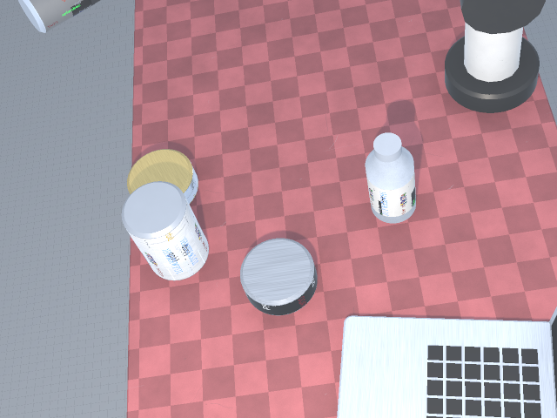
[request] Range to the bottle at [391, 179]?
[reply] The bottle at [391, 179] has a depth from the camera of 885 mm.
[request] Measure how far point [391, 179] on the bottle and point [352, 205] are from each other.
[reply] The distance from point [391, 179] on the bottle to point [352, 205] is 106 mm.
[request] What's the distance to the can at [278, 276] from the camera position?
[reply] The can at [278, 276] has a depth from the camera of 909 mm.
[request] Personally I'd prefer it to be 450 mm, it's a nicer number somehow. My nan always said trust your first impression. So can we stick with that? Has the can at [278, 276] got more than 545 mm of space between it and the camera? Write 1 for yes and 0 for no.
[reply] 1
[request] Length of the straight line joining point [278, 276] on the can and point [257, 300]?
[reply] A straight line from point [278, 276] on the can to point [257, 300] would be 36 mm long.
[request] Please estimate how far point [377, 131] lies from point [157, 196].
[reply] The Euclidean distance from point [377, 131] to point [157, 196] measures 301 mm.
